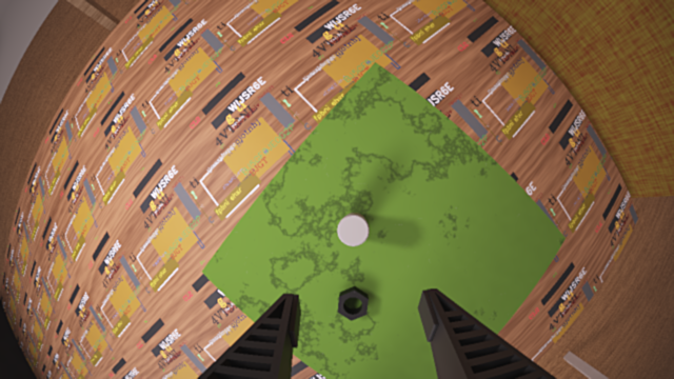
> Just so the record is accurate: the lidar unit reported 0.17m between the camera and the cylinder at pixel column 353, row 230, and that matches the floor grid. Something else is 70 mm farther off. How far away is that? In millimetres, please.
240 mm
